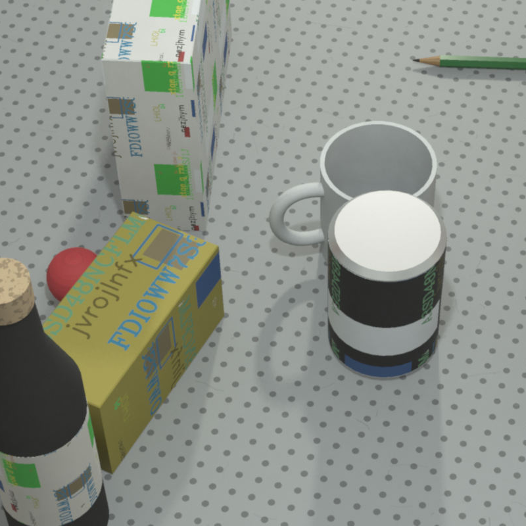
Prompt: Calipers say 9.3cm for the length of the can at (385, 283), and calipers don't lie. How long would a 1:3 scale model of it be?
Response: 3.1cm

